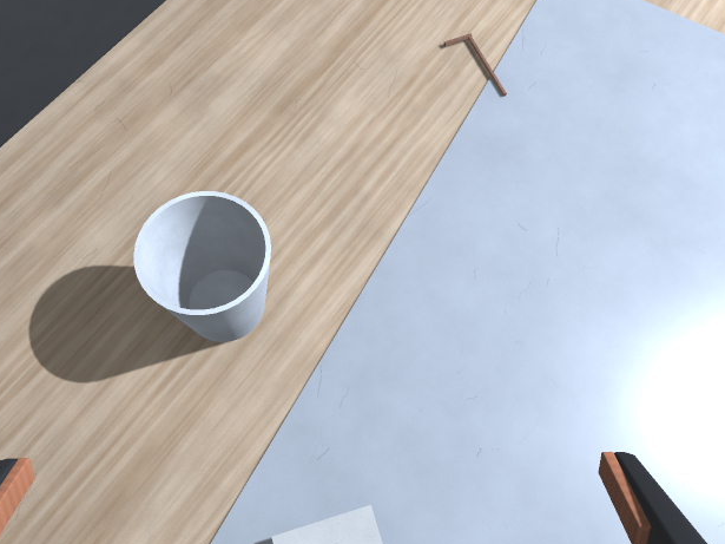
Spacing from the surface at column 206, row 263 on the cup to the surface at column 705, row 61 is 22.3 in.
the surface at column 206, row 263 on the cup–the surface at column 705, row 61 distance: 22.3 in
